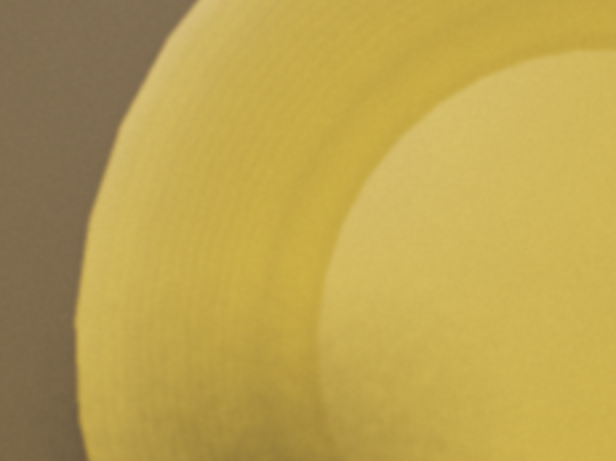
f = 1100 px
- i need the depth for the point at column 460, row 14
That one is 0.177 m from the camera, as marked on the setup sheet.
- It's 0.177 m, as stated.
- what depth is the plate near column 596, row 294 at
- The depth is 0.184 m.
